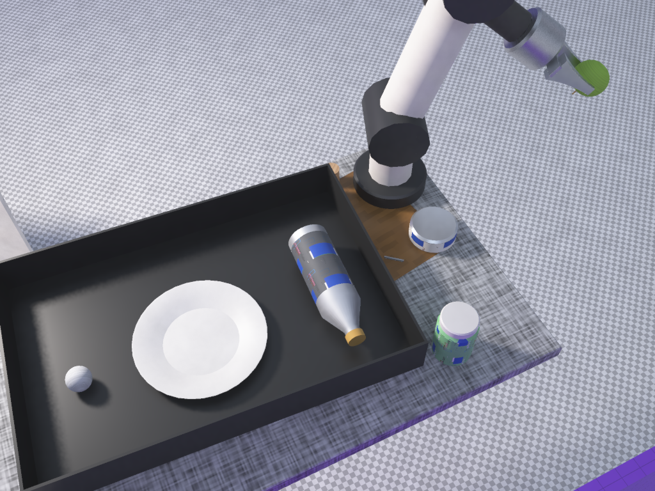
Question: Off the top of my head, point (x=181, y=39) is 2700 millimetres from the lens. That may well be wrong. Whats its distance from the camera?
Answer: Point (x=181, y=39) has a depth from the camera of 3020 millimetres.

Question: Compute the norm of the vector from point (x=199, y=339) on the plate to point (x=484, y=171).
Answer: Straight-line distance, point (x=199, y=339) on the plate to point (x=484, y=171): 1671 millimetres.

